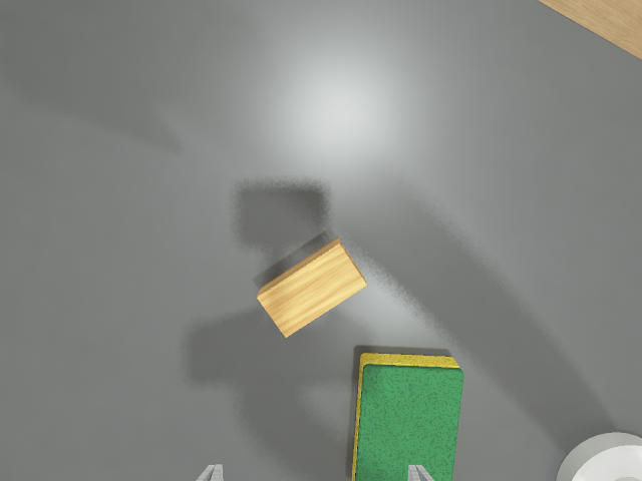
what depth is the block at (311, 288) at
321 mm.
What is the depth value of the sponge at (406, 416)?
337 mm.
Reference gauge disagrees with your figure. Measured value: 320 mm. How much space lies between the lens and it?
320 mm.
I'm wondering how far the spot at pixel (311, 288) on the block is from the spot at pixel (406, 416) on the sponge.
114 mm.
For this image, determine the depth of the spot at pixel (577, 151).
315 mm.
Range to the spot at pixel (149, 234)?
321 mm.
